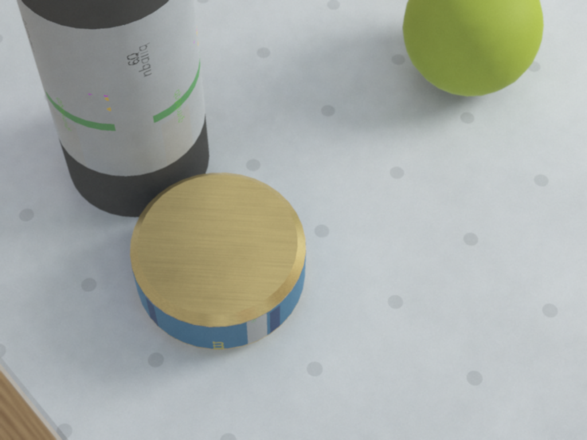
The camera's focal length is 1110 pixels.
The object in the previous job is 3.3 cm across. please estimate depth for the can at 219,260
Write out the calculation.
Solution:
True size ≈ 8.3 cm
Endpoints: (130, 260), (305, 260)
Size in pixels = 305 − 130 = 175 px
Depth = focal length × true size / size in pixels = 1110 × 8.3 / 175 = 52.6 cm
